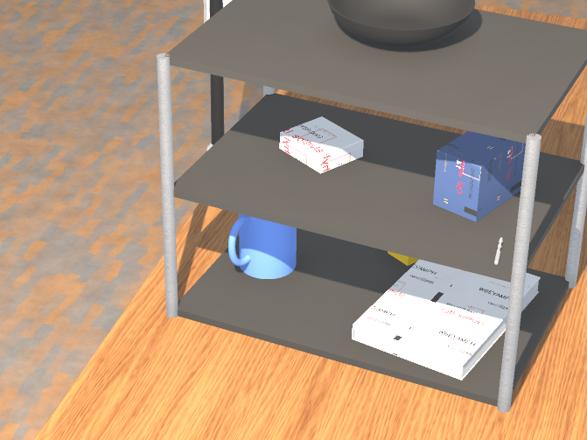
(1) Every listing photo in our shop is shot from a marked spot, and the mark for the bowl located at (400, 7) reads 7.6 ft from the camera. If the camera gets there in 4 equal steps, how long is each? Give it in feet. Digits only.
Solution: 1.9
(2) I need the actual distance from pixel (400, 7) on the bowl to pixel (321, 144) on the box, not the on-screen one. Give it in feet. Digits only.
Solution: 0.8
